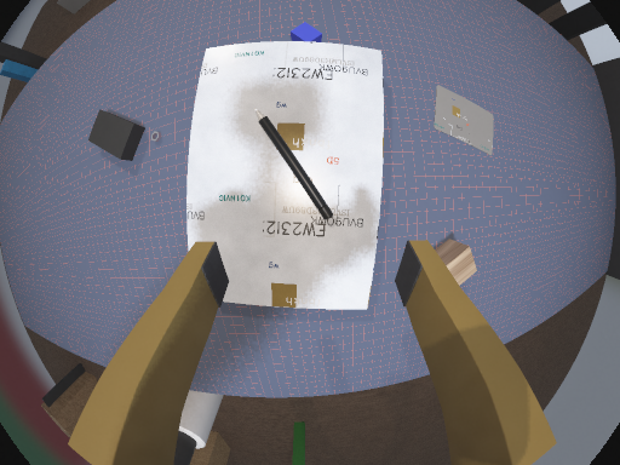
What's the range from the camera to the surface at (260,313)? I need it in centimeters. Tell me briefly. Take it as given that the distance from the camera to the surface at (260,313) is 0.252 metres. That's 25.2 cm.
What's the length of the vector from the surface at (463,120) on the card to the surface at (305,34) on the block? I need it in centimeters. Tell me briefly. It comes to 21.3 cm.
